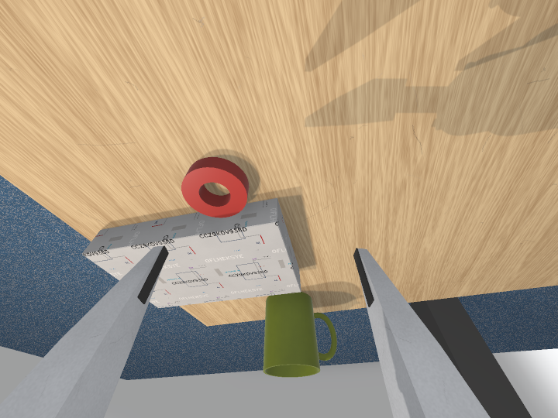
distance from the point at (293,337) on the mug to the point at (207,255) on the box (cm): 20.1
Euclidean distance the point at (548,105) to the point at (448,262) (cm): 23.5
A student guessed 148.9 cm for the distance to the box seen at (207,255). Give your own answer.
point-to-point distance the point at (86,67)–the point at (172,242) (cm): 16.7
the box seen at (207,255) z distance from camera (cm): 26.1
